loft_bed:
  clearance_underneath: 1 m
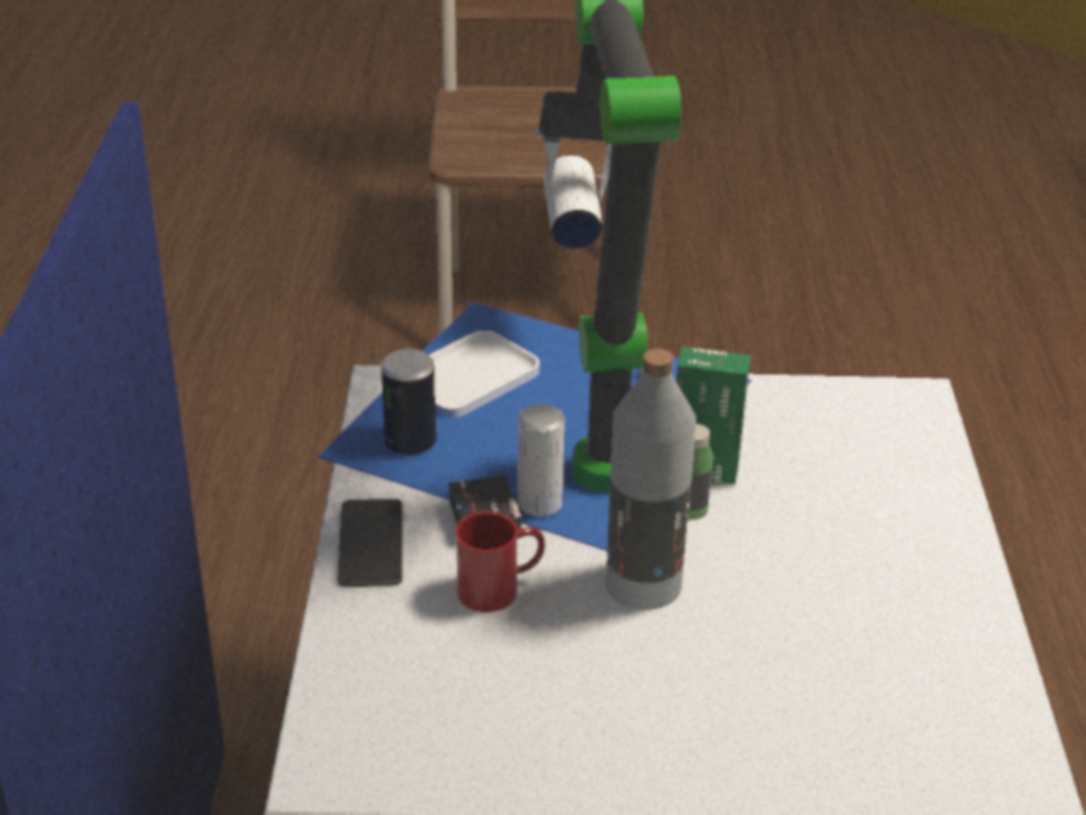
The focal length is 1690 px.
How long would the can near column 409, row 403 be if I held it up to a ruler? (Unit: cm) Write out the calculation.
Distance from the camera ≈ 209.0 cm
Endpoints: (406, 350), (411, 455)
Size in pixels = √((411 - 406)² + (455 - 350)²) = 105 px
True size = distance from the camera · size in pixels / focal length = 209.0 · 105 / 1690 = 13.0 cm
